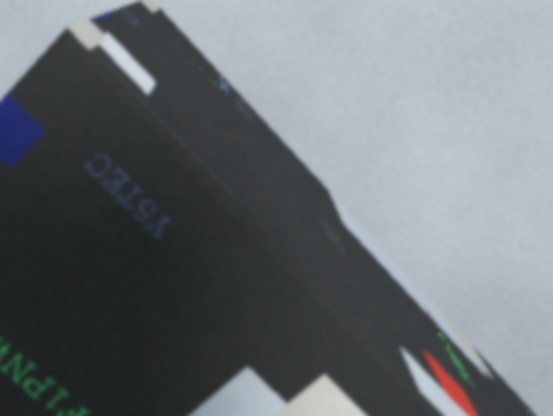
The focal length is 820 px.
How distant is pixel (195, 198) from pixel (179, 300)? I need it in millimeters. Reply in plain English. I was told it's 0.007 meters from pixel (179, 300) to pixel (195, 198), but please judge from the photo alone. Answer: Pixel (179, 300) and pixel (195, 198) are 9 mm apart.
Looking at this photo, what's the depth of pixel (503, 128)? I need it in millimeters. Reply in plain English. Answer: Pixel (503, 128) sits 147 mm from the camera.
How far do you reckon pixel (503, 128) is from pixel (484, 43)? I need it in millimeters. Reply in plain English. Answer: Between pixel (503, 128) and pixel (484, 43), the distance is 15 mm.
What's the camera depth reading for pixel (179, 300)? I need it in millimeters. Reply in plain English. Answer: Pixel (179, 300) sits 71 mm from the camera.
